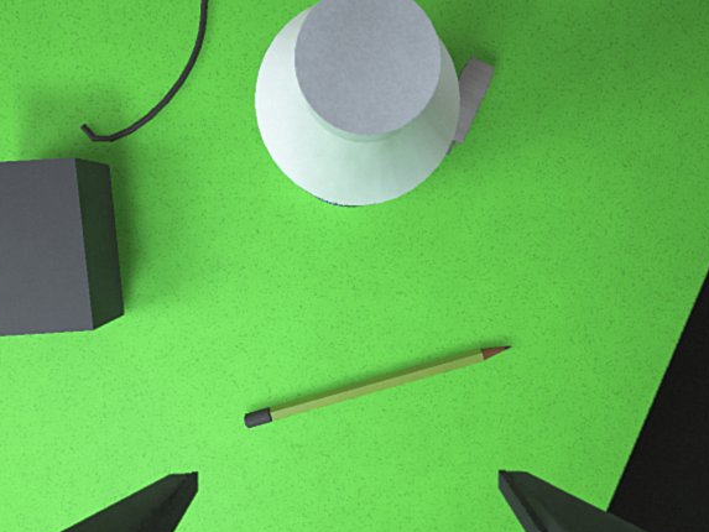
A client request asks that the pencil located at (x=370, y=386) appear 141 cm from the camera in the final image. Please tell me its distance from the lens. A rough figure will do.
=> roughly 26 cm
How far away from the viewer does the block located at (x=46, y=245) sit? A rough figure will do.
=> roughly 22 cm
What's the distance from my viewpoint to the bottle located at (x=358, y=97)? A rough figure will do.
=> roughly 11 cm
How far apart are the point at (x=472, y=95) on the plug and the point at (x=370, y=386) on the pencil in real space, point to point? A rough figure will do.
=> roughly 14 cm
